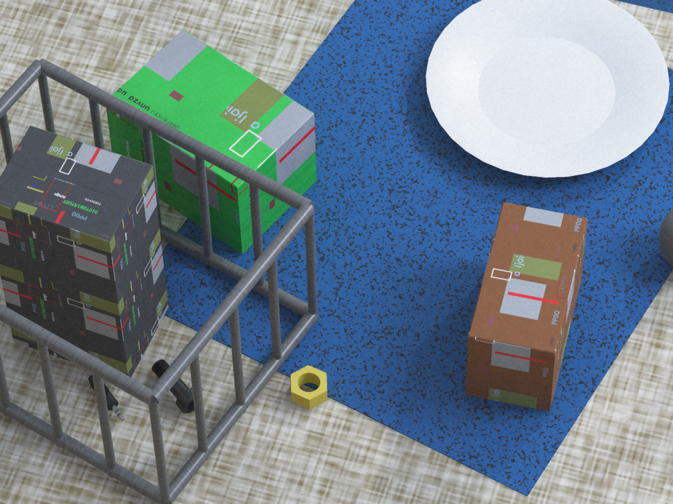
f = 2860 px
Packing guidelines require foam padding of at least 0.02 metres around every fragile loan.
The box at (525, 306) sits 2.01 metres from the camera.
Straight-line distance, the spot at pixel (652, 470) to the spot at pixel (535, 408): 0.1 metres.
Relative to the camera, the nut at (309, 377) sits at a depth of 2.06 metres.
